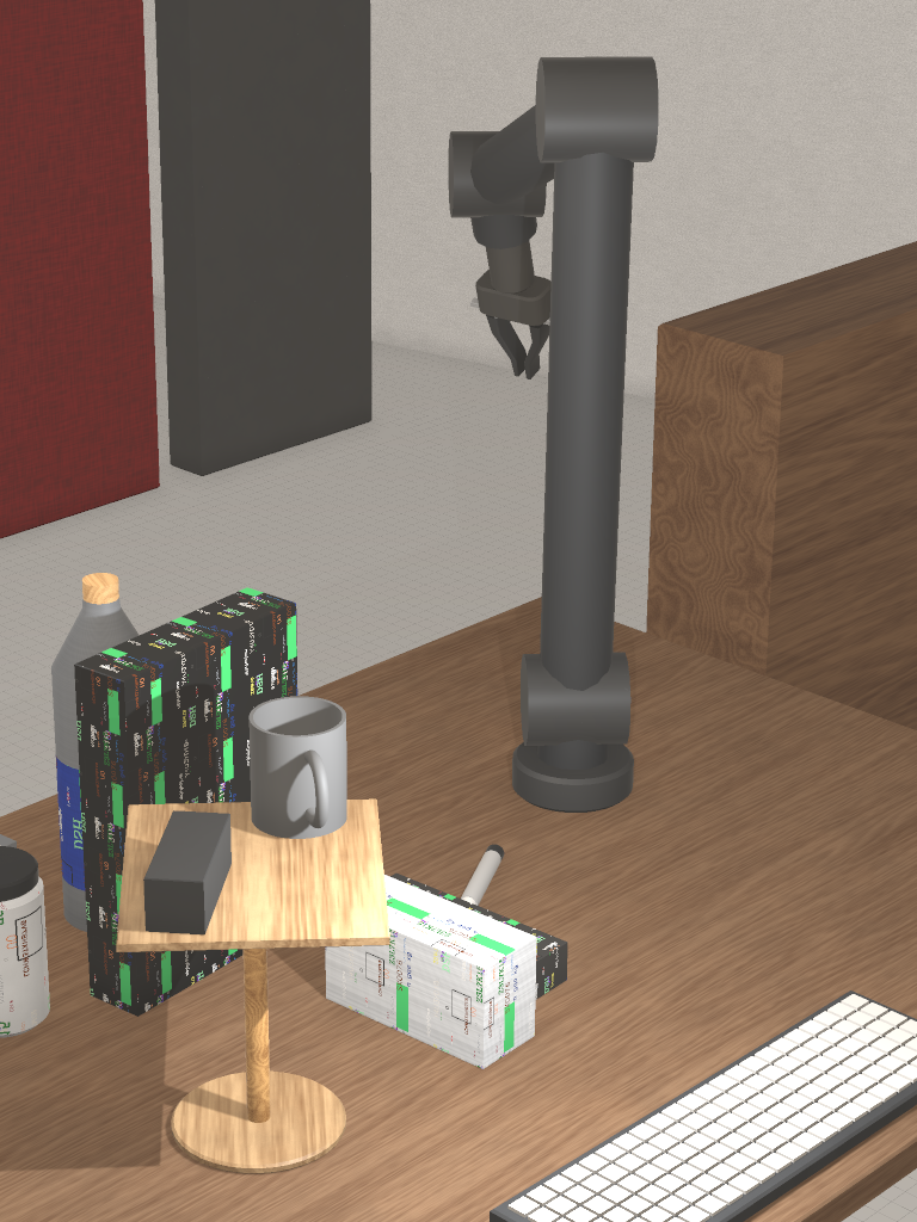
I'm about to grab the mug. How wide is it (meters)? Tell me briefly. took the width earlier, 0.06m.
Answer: 0.06m
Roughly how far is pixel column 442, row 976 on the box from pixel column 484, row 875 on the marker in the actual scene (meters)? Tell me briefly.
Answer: It comes to 0.24m.
